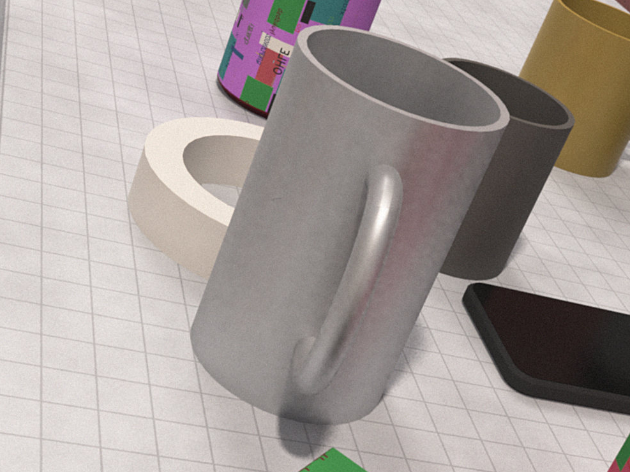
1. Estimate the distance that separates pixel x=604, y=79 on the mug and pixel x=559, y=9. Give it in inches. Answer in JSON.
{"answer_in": 1.9}
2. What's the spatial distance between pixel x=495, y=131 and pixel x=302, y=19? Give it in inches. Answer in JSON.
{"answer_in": 9.5}
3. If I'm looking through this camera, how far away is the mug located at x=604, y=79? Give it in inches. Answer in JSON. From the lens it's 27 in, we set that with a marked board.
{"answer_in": 27}
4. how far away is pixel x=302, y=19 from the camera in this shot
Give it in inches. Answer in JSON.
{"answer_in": 23.2}
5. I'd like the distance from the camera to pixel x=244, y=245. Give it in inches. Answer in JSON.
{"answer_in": 15.2}
